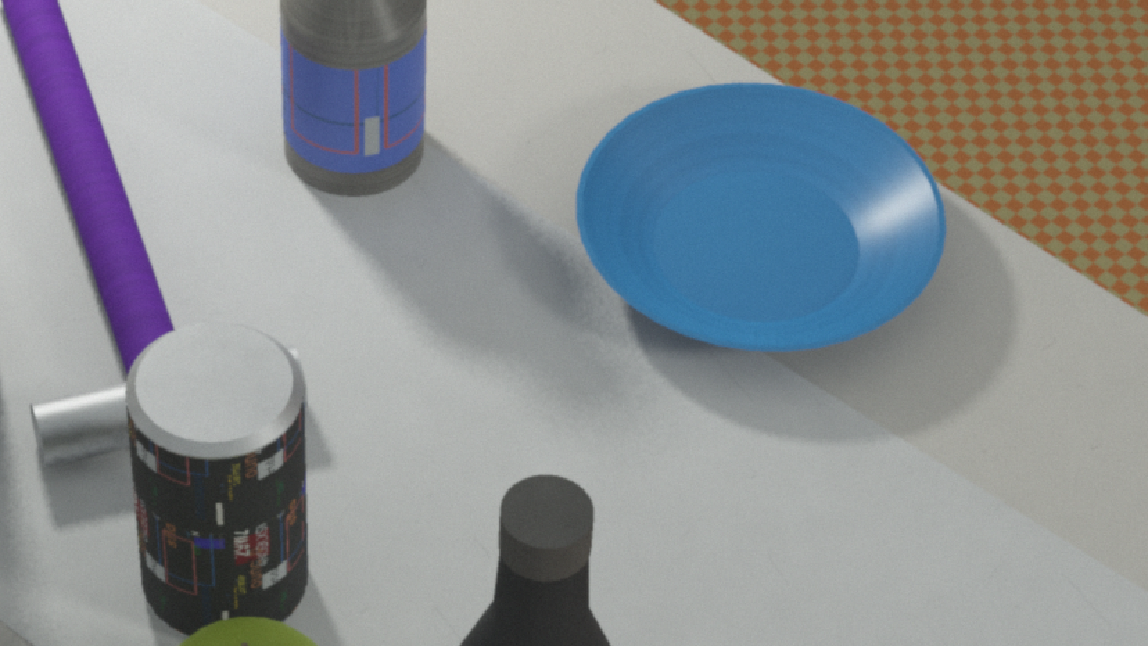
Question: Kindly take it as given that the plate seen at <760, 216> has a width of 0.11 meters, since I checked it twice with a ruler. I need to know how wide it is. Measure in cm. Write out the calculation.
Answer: Actual size = 11.0 cm (given)
Answer: 11.0 cm
